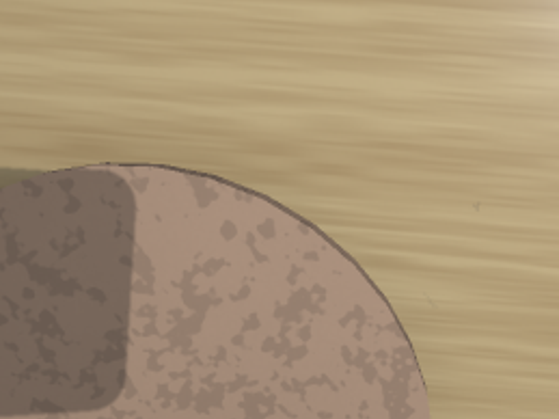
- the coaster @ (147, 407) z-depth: 11 cm
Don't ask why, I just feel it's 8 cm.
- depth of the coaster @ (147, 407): 11 cm
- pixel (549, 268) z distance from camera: 10 cm
